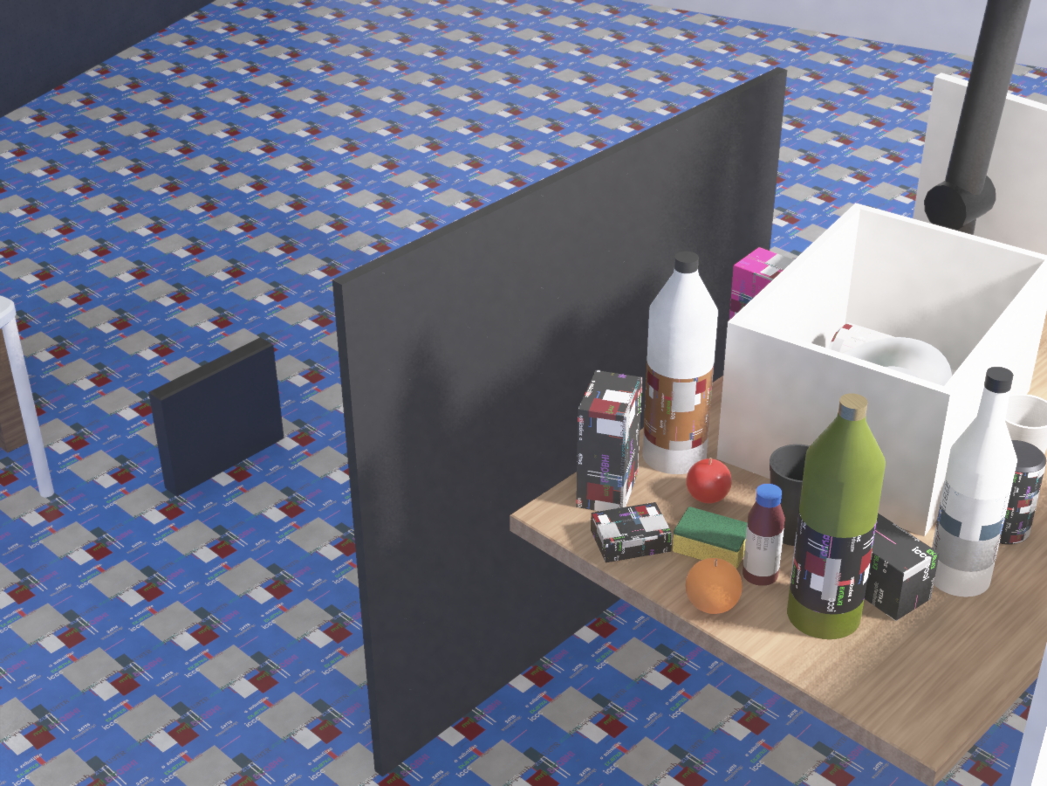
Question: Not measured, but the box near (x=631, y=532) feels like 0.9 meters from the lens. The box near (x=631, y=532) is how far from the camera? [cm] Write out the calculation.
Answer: Real span ≈ 9.5 cm
Edge pixels: (594, 538), (668, 526)
Span in pixels = sqrt((668 - 594)^2 + (538 - 526)^2) = 75 px
Focal length ≈ 1540 px
Depth = focal length * real span / span in pixels = 1540 * 9.5 / 75 = 195.1 cm
